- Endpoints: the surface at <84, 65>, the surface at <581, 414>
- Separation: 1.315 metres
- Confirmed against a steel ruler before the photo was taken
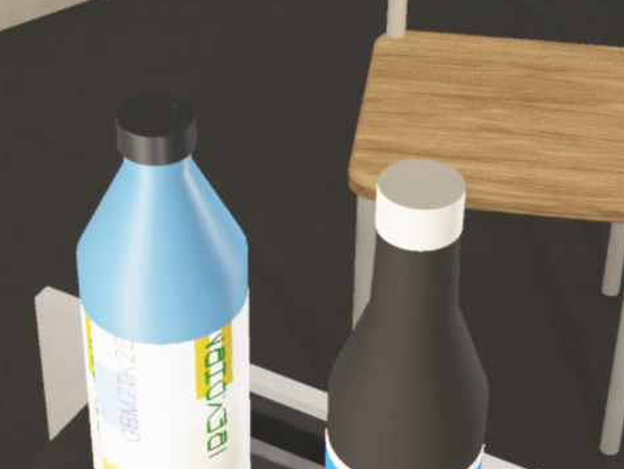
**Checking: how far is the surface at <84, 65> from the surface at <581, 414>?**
1.315 metres.

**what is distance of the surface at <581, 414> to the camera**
Around 2.72 metres.

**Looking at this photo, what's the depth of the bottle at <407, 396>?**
Around 0.632 metres.

